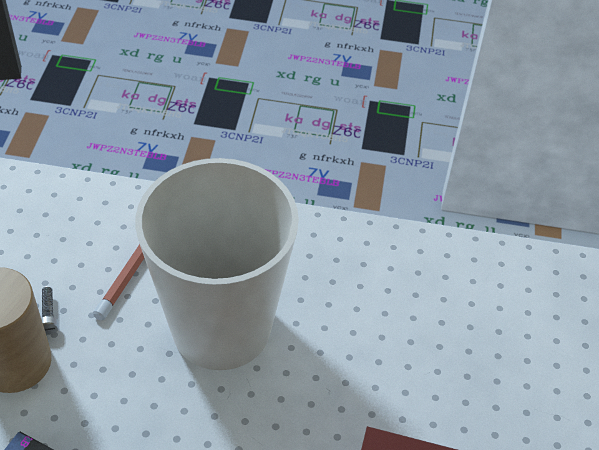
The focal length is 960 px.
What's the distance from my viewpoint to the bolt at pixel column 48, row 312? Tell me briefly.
0.51 metres or so.
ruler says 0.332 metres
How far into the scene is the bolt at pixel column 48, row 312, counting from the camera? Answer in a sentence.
It's 0.332 metres, as stated.
